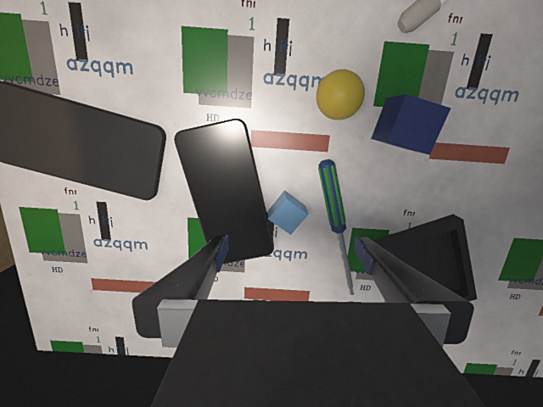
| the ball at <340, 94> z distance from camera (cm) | 20.8 |
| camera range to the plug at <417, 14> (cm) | 21.3 |
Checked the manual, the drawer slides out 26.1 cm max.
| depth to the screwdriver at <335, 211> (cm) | 26.2 |
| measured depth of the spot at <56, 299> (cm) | 31.3 |
